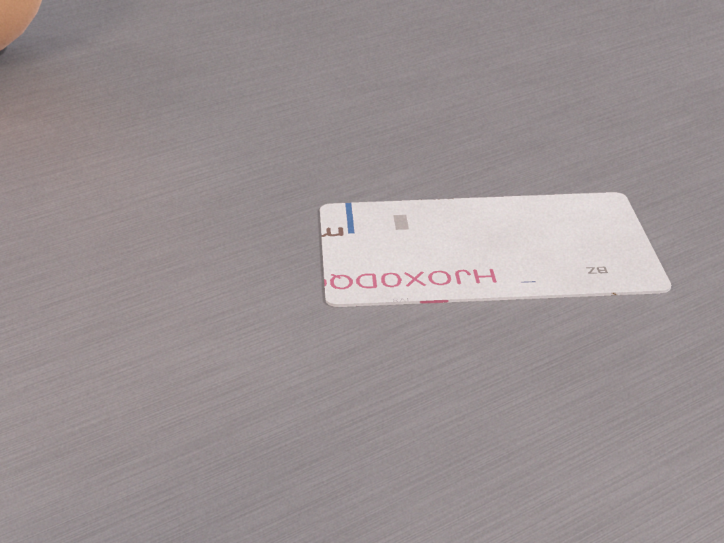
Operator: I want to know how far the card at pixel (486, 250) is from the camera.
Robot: 34.1 centimeters
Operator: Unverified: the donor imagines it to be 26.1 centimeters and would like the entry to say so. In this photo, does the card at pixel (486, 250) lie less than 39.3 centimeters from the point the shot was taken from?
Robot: yep
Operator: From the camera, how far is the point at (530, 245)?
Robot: 34.3 centimeters
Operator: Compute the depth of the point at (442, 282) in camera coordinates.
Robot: 32.7 centimeters
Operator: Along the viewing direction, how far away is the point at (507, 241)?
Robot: 34.5 centimeters
